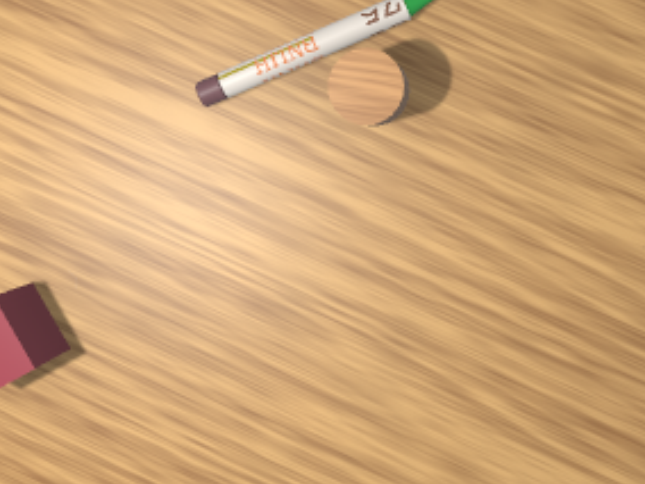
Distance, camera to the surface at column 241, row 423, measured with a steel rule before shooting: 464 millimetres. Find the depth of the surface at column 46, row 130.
461 millimetres from the camera.
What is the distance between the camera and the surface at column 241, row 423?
The answer is 464 millimetres.
